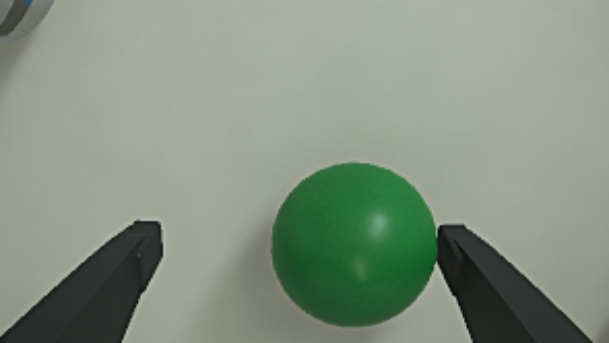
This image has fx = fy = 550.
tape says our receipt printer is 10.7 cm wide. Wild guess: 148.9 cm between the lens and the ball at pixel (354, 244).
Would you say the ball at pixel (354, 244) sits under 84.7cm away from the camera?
Yes
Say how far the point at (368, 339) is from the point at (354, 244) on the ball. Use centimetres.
6.9
